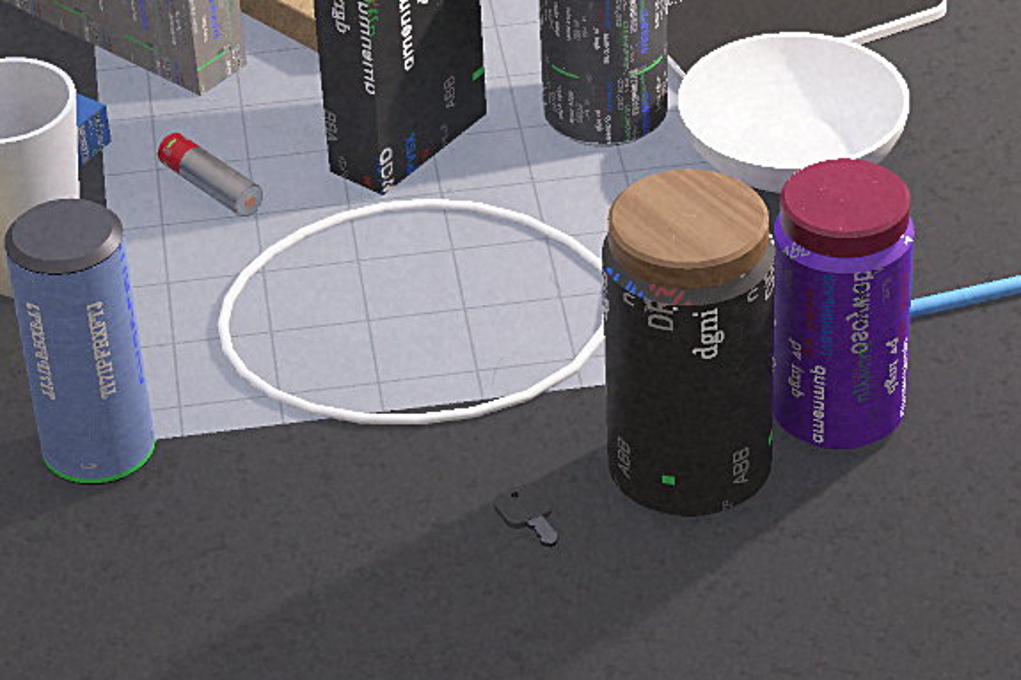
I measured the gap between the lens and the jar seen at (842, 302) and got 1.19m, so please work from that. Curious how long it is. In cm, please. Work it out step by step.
Distance from the camera ≈ 119.0 cm (your figure)
Edges: (841, 448), (845, 159)
Span in the image = √((845 - 841)² + (448 - 159)²) = 289 px
Focal length ≈ 3280 px
Physical span = distance from the camera · span in the image / focal length = 119.0 · 289 / 3280 = 10.5 cm
